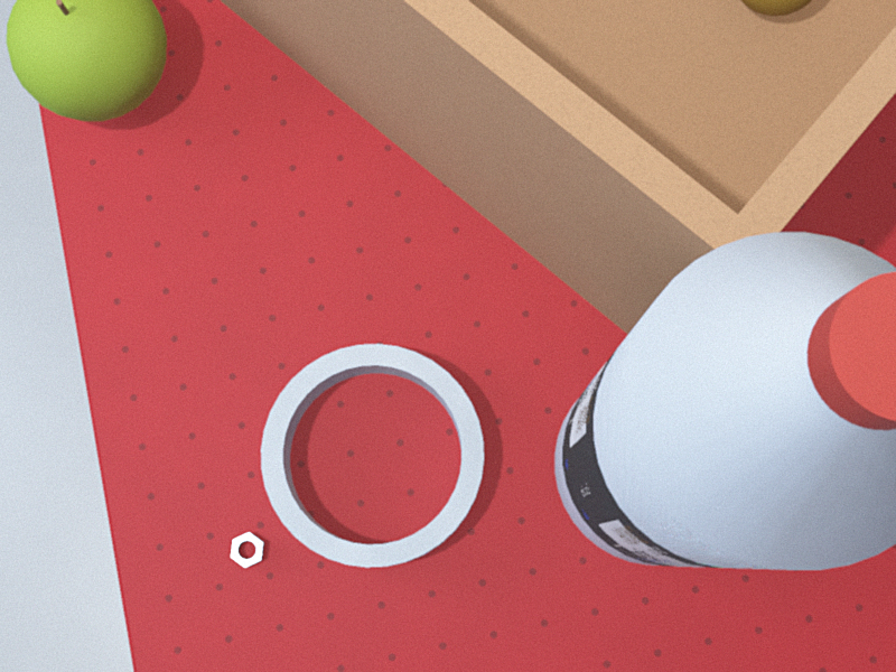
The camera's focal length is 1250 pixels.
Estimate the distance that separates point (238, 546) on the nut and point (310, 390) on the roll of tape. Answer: 7.5 centimetres
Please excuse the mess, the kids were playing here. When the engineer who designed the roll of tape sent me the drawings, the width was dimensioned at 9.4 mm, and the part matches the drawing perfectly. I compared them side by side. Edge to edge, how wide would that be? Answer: It looks closer to 9.4 centimetres, so I'd double-check that 9.4 mm.
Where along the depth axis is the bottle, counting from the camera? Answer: 28.4 centimetres
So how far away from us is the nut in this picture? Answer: 53.9 centimetres
